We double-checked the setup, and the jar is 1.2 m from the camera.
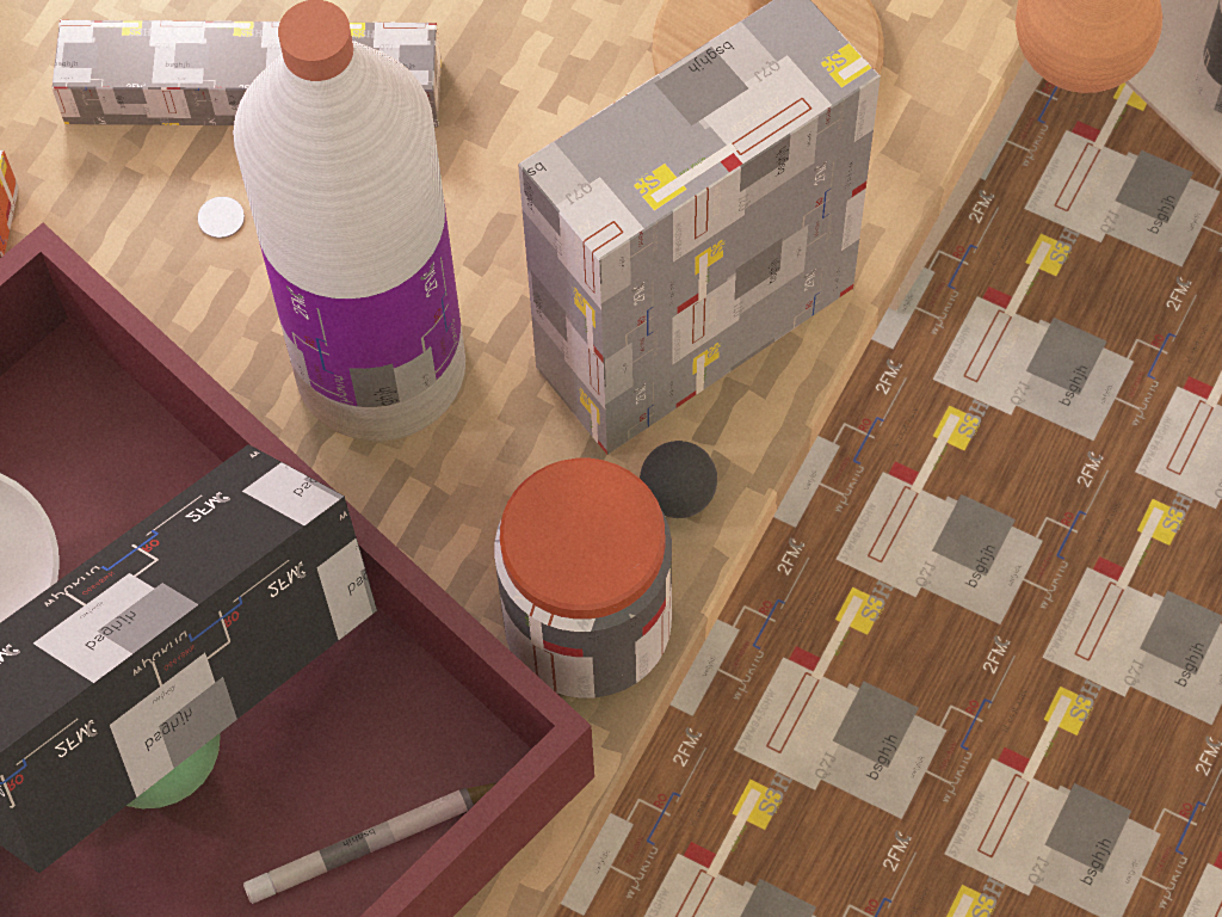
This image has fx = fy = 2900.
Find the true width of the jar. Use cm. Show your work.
Distance: about 120.0 cm (from the question)
Opposite edges: (498, 578), (671, 578)
Apparent span = 671 - 498 = 173 px
Actual span = distance * apparent span / focal length = 120.0 * 173 / 2900 = 7.2 cm
